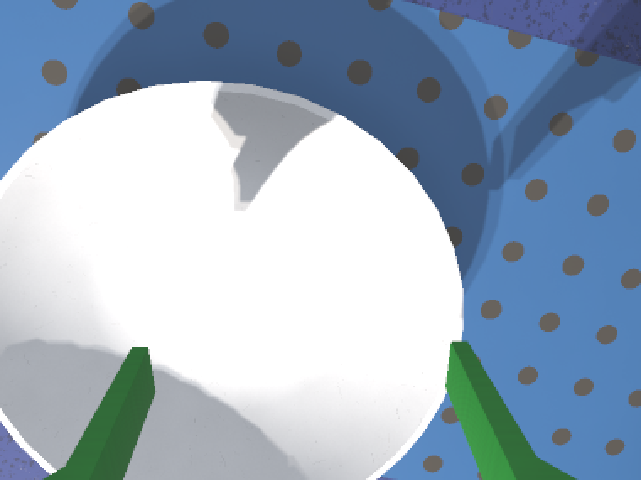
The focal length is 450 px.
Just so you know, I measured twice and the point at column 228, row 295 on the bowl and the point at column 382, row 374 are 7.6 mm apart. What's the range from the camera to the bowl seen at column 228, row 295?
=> 20.7 cm.
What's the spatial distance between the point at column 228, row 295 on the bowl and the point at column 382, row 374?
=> Roughly 7.6 cm. The 7.6 mm figure must have the wrong number or unit.
